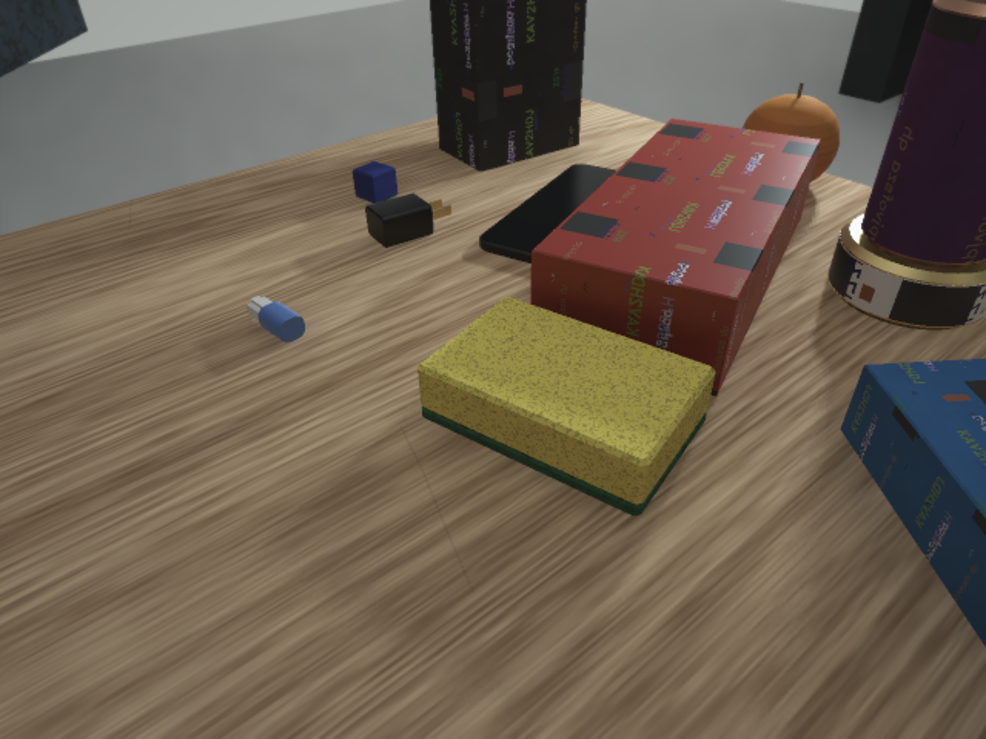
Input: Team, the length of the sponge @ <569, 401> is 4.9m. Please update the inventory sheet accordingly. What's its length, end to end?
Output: That 4.9m doesn't fit this picture. I'd estimate 0.115m.
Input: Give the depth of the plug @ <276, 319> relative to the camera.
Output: 0.381m
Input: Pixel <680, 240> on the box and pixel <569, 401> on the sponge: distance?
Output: 0.115m
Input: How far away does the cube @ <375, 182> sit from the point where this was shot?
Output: 0.518m
